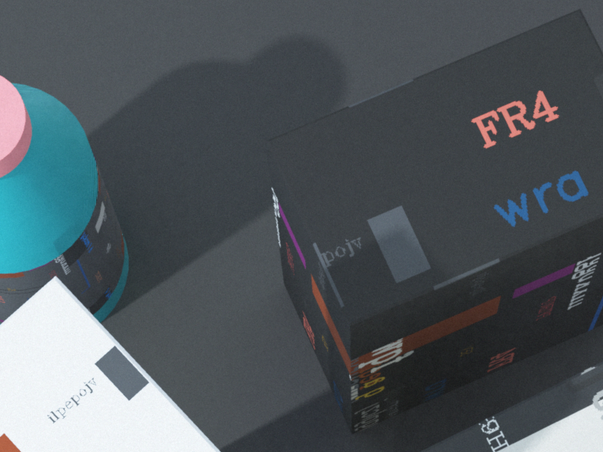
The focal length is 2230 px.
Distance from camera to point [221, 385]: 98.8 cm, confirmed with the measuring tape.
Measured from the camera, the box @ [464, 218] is 79.2 cm away.
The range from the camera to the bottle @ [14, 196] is 83.6 cm.
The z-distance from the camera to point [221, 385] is 98.8 cm.
